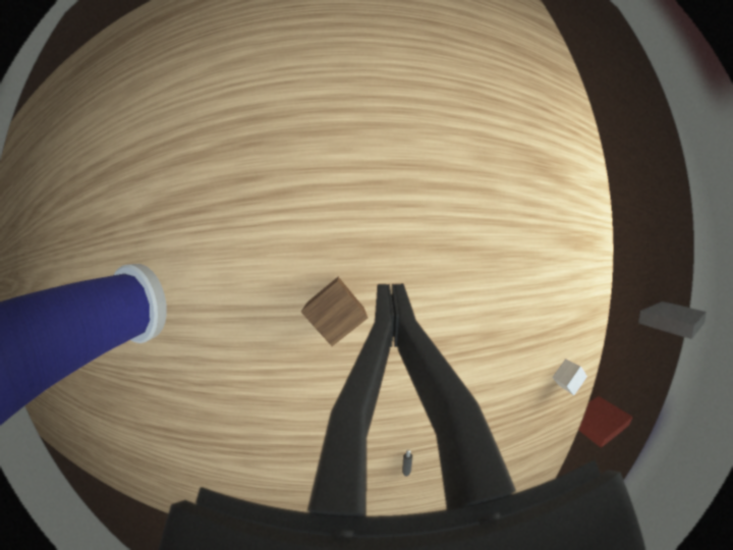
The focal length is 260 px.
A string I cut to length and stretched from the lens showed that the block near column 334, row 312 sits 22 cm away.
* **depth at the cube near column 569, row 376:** 28 cm
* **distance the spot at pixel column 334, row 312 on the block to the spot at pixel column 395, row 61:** 30 cm
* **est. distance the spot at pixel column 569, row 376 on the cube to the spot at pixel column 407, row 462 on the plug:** 27 cm
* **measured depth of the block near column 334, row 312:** 22 cm
